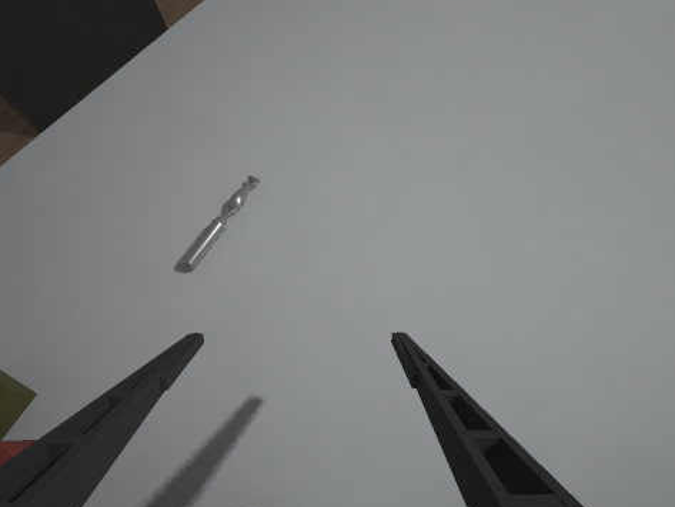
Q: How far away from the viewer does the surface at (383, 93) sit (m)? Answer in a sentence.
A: The surface at (383, 93) has a depth from the camera of 0.328m.
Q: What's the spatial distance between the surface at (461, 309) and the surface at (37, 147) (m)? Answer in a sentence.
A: Taking depth into account, the surface at (461, 309) and the surface at (37, 147) are 0.389m apart.
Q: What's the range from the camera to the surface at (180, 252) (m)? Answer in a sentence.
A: In camera coordinates, the surface at (180, 252) has a depth of 0.257m.
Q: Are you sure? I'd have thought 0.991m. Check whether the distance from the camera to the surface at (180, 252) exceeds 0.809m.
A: Nope.
